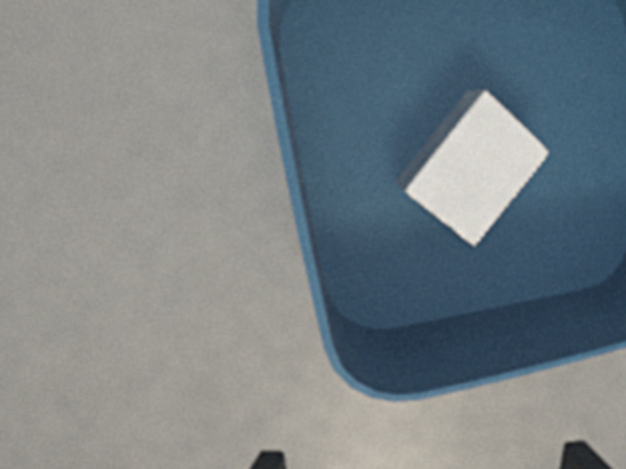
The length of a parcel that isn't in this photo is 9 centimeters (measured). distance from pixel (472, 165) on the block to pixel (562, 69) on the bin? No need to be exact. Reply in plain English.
The straight-line distance between pixel (472, 165) on the block and pixel (562, 69) on the bin is 9 centimeters.
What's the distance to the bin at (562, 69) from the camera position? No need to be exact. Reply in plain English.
The range from the camera to the bin at (562, 69) is 21 centimeters.
